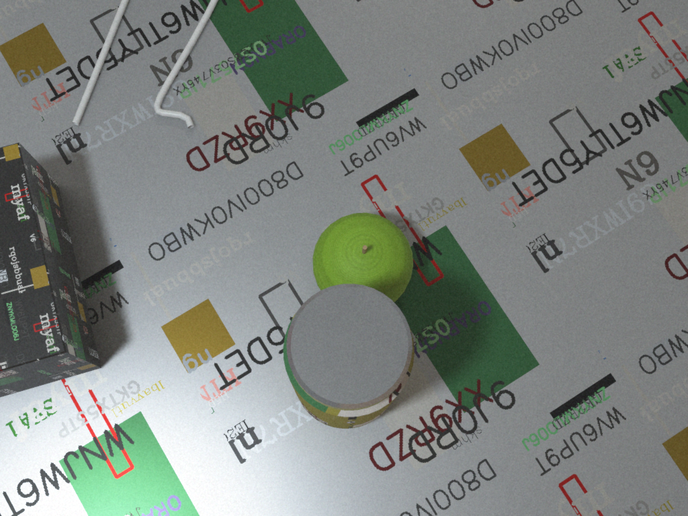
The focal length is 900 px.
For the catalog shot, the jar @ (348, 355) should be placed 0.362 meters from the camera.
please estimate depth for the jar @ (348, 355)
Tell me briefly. Maybe 0.407 meters.
